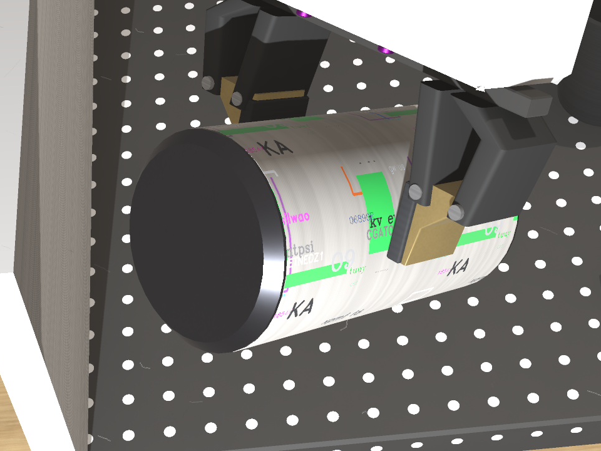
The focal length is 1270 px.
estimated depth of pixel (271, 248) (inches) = 13.7
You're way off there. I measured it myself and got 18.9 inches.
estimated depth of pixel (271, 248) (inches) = 18.9
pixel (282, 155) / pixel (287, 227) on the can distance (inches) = 1.3
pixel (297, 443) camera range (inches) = 35.3
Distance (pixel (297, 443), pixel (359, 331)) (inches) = 4.1
